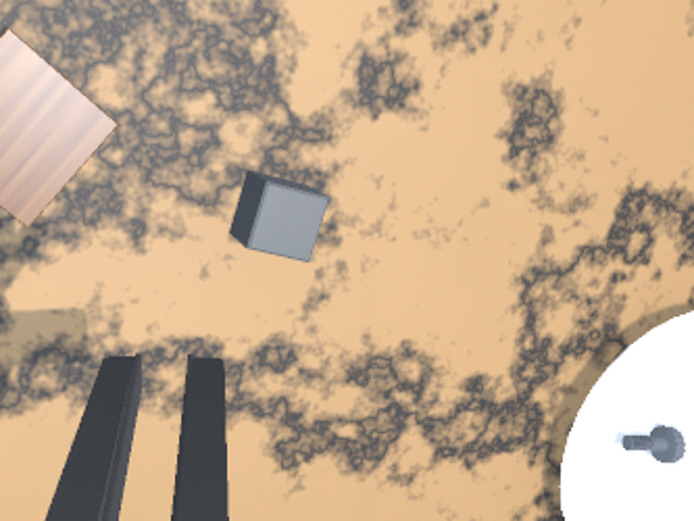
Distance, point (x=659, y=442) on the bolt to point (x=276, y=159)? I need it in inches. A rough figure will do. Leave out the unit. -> 10
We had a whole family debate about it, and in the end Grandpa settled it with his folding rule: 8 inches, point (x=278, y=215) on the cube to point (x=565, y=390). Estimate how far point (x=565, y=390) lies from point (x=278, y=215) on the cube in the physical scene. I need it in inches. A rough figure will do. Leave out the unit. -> 8
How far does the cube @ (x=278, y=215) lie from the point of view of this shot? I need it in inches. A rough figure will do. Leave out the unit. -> 13
